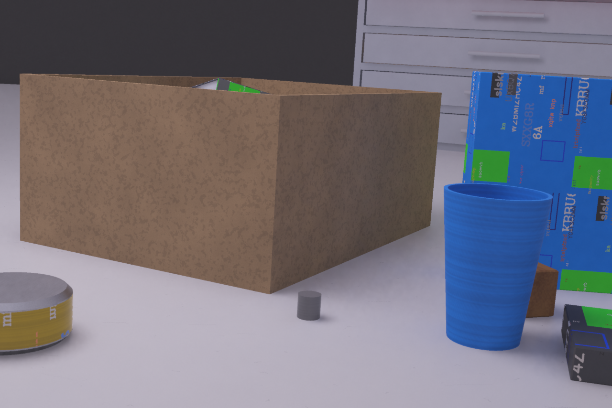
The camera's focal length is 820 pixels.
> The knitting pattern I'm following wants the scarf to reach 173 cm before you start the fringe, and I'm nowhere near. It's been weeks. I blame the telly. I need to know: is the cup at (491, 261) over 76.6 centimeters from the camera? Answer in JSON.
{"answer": false}
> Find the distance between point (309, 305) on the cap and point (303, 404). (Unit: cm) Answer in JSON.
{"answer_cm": 15.9}
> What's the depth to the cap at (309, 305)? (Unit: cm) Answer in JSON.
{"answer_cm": 63.5}
